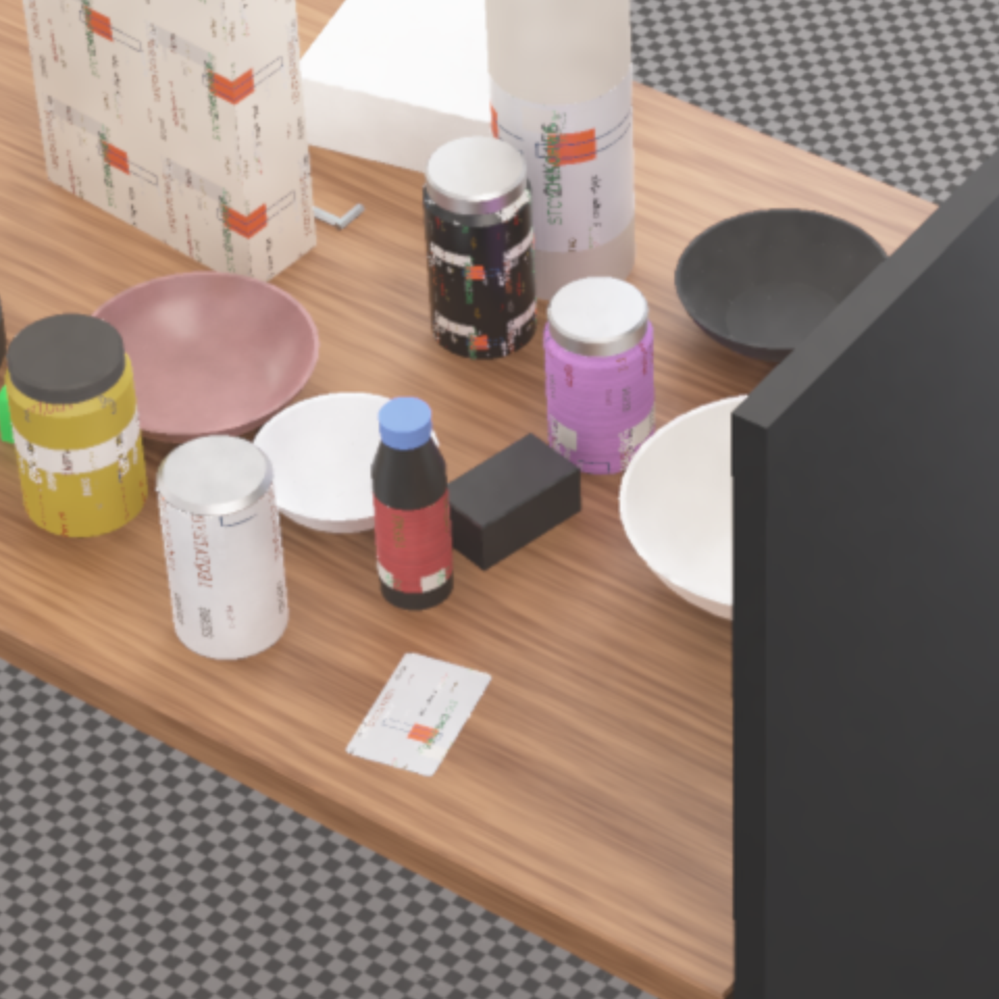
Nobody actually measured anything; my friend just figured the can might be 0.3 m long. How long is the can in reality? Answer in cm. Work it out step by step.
Depth ≈ 251.4 cm
Edge pixels: (211, 438), (233, 658)
Span in pixels = √((233 − 211)² + (658 − 438)²) = 221 px
Focal length ≈ 4410 px
True span = depth × span in pixels ÷ focal length = 251.4 × 221 ÷ 4410 = 12.6 cm
